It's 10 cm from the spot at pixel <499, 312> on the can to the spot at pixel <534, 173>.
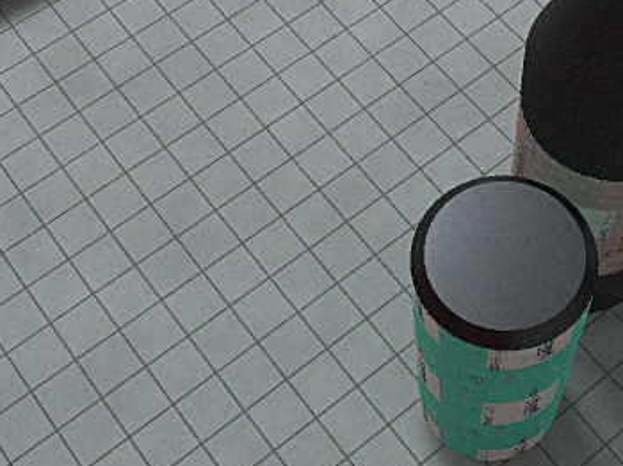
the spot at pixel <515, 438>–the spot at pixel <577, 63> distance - 20 cm
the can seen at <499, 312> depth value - 41 cm
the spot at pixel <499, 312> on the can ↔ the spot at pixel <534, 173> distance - 10 cm
